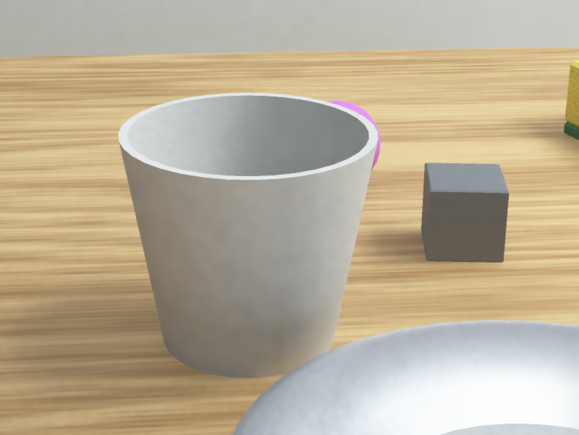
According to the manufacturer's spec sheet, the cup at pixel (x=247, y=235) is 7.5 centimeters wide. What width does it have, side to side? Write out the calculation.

True size ≈ 7.5 cm (from the question)
Answer: 7.5 cm
